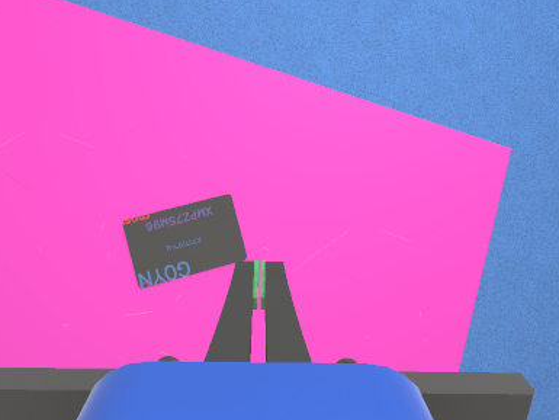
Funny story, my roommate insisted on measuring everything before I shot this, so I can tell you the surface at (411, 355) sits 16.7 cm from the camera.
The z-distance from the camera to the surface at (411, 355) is 16.7 cm.
